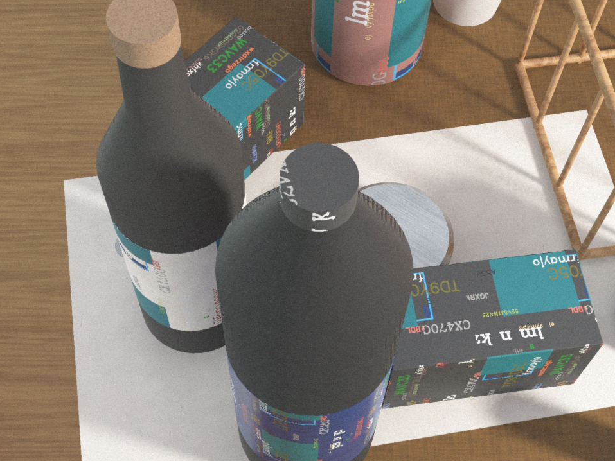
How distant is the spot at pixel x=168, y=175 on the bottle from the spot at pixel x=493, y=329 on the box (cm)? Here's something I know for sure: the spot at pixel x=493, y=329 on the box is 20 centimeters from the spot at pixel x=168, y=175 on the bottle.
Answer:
20 centimeters, going by the figure you gave.
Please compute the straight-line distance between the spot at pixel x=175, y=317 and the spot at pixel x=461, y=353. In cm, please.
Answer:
Straight line: 15.2 centimeters.
